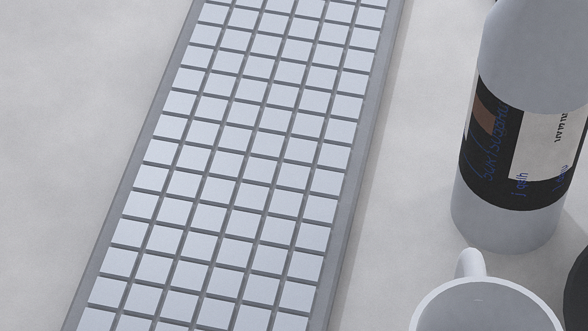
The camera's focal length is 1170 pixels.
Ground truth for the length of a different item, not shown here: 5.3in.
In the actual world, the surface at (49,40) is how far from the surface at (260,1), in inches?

5.3in.

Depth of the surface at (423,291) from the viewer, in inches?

24.4in.

